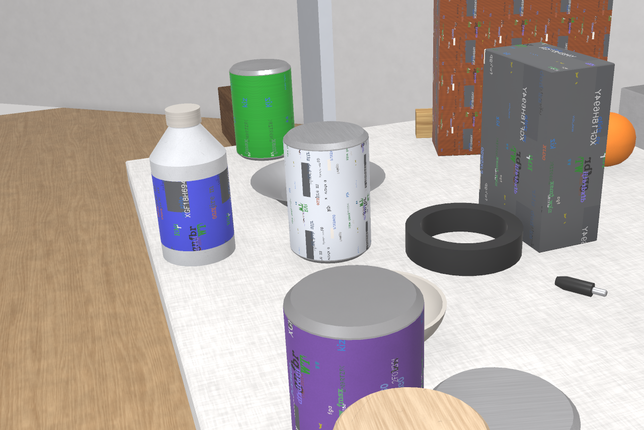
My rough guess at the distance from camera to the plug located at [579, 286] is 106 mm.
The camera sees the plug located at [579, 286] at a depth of 610 mm.
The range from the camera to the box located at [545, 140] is 646 mm.
